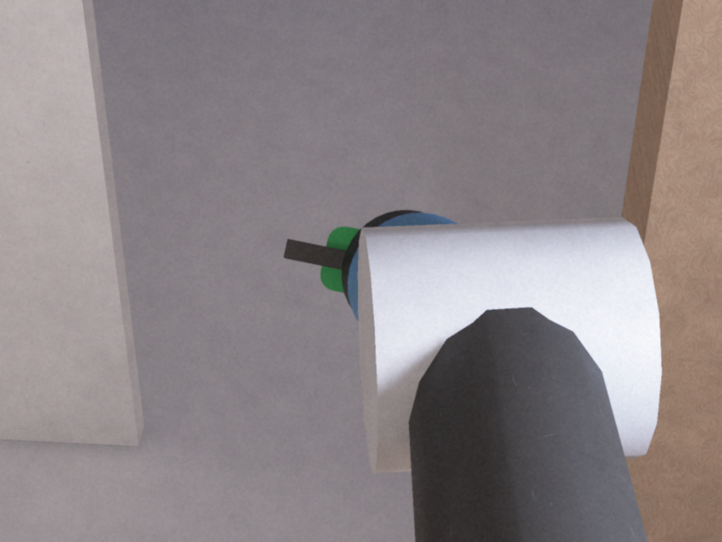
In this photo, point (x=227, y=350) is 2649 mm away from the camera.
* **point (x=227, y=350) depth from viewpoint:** 2649 mm.
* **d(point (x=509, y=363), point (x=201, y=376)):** 2098 mm.
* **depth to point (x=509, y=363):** 528 mm.
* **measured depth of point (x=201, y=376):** 2590 mm.
